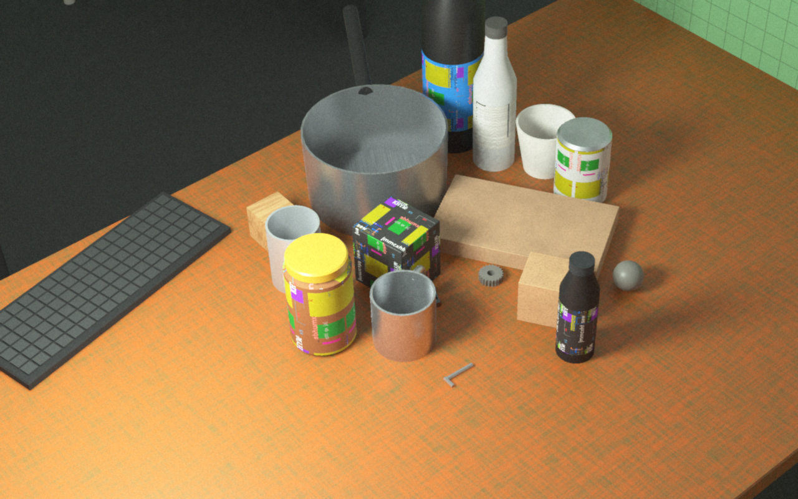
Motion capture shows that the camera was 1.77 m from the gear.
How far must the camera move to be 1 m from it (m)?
0.77 m
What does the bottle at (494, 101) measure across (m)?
0.06 m
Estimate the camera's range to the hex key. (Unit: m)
1.65 m
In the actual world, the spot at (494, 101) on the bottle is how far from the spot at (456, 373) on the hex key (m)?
0.41 m
